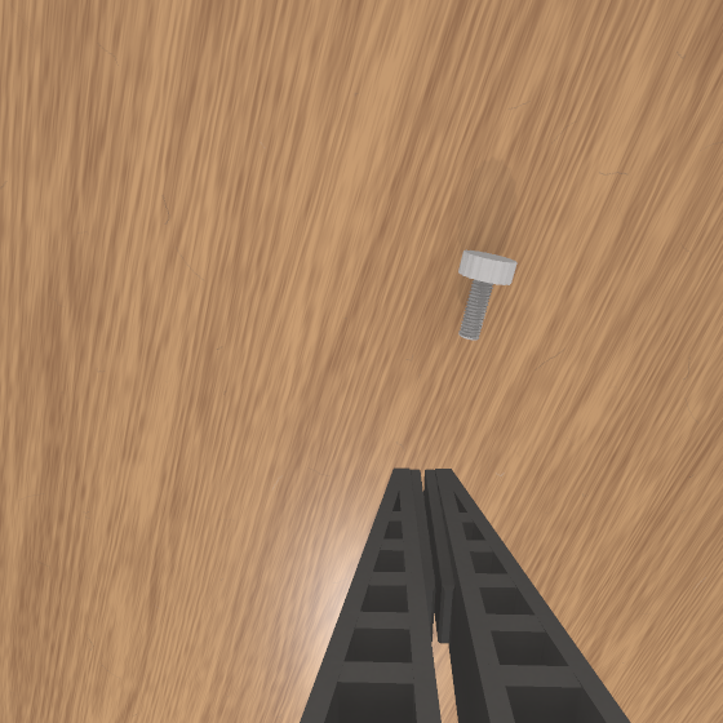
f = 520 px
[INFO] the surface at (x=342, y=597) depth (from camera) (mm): 249
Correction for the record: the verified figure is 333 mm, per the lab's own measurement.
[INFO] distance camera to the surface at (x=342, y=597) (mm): 333
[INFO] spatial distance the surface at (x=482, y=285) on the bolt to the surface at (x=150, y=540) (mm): 243
